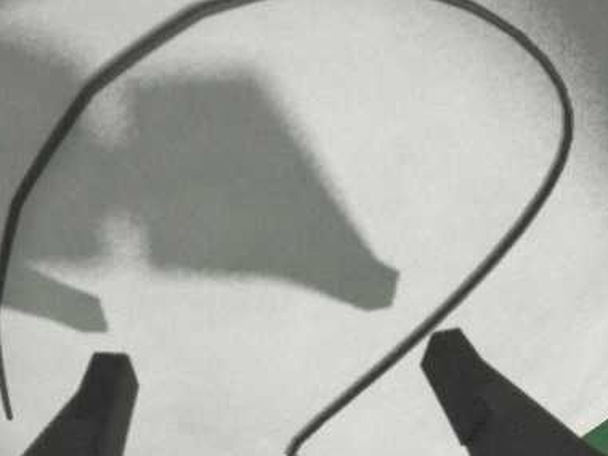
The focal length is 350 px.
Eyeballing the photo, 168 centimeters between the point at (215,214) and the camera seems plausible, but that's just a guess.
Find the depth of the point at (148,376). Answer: 9.5 centimeters
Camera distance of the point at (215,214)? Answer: 7.9 centimeters
